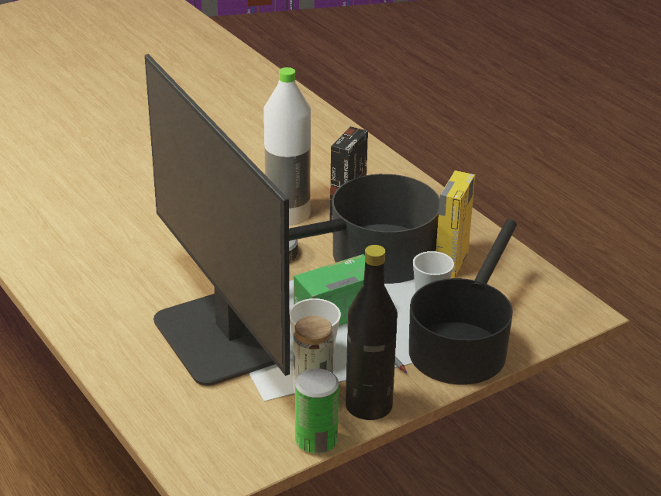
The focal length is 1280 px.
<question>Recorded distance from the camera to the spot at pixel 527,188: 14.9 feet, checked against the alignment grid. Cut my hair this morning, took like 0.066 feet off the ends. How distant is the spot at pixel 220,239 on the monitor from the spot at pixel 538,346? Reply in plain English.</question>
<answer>Measured point to point, the spot at pixel 220,239 on the monitor and the spot at pixel 538,346 are 2.3 feet apart.</answer>
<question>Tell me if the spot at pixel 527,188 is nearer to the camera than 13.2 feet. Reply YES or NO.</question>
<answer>NO.</answer>
